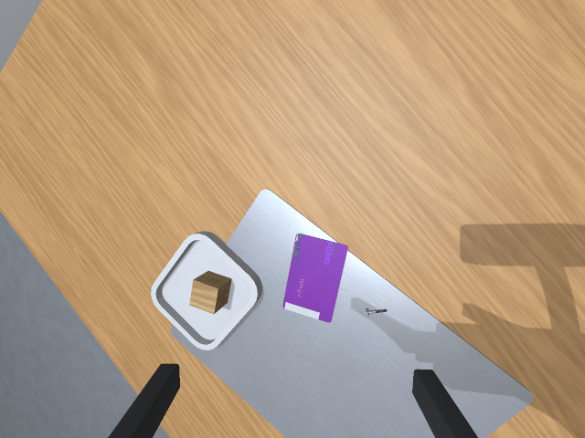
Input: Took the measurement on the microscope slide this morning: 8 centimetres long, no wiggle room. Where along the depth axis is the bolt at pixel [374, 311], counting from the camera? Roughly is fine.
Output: ~32 centimetres
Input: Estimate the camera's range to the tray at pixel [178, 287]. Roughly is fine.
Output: ~39 centimetres
